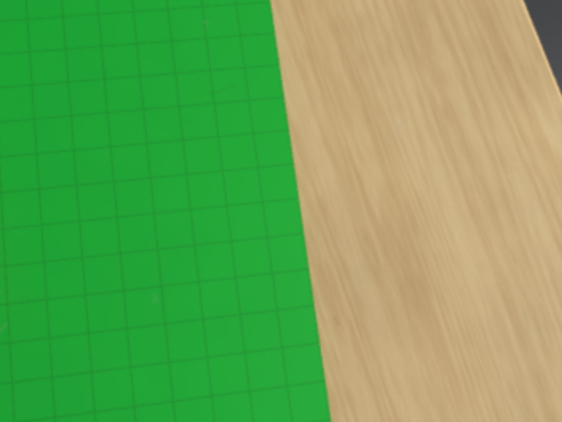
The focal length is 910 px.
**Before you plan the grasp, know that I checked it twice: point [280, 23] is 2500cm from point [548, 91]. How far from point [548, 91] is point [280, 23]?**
It looks closer to 11.2cm, so I'd double-check that 2500cm.

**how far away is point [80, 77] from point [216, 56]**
5.2cm

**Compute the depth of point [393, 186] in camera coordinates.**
34.8cm

